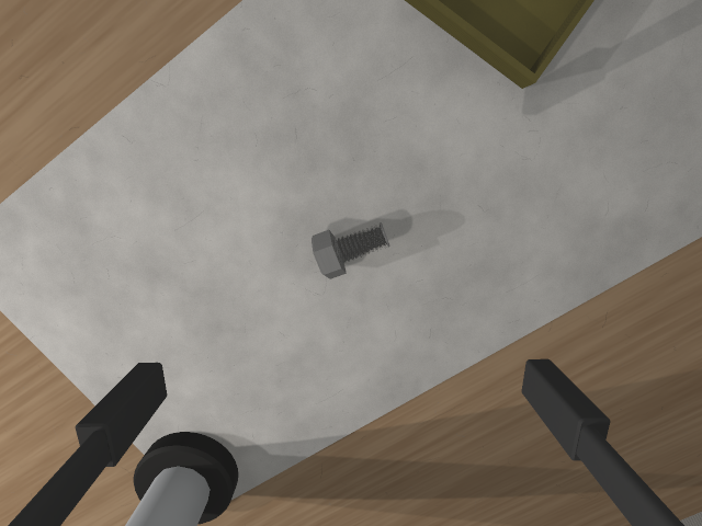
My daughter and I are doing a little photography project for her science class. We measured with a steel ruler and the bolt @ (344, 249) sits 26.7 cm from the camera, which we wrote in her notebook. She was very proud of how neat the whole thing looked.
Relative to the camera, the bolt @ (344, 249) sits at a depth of 26.7 cm.
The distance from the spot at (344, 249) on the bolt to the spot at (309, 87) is 11.7 cm.
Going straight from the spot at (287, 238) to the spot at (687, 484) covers 43.8 cm.
